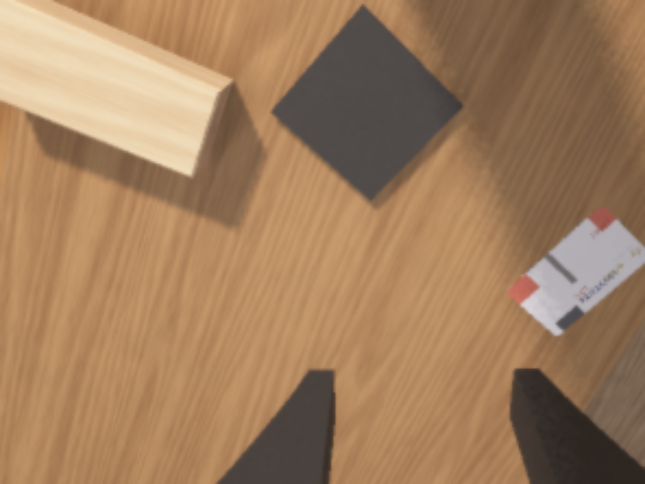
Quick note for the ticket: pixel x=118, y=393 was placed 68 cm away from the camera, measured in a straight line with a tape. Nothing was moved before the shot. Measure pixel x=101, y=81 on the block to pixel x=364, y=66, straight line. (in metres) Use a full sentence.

A straight line from pixel x=101, y=81 on the block to pixel x=364, y=66 would be 0.195m long.

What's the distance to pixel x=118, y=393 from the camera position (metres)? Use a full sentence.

Measured from the camera, pixel x=118, y=393 is 0.68m away.

